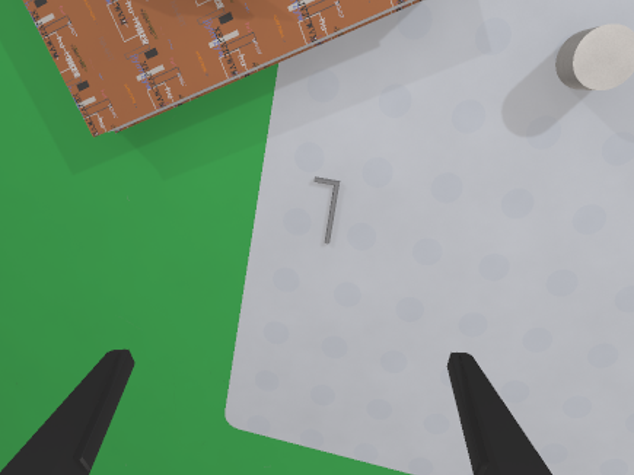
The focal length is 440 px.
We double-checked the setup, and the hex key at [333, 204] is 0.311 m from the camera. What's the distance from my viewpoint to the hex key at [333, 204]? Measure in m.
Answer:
0.311 m.
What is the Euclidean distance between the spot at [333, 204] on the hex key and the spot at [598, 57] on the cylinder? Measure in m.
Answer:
0.179 m.
